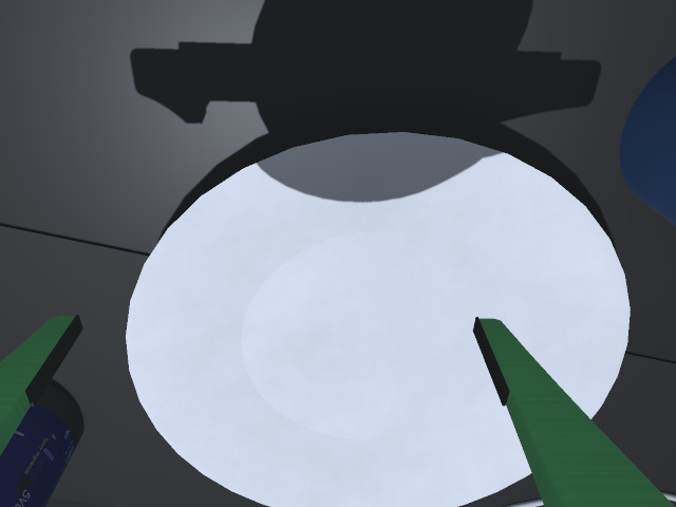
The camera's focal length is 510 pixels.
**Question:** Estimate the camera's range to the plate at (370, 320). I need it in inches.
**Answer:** 11 inches

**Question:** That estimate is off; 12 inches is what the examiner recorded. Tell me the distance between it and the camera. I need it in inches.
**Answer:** 12 inches

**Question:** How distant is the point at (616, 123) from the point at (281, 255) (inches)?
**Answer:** 7 inches

